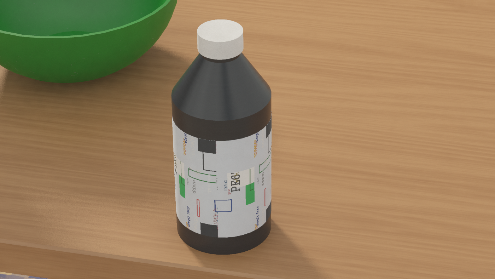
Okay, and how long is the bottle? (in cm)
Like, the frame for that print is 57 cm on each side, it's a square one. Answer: 16.5 cm
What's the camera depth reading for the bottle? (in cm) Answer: 94.9 cm
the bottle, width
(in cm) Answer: 6.6 cm
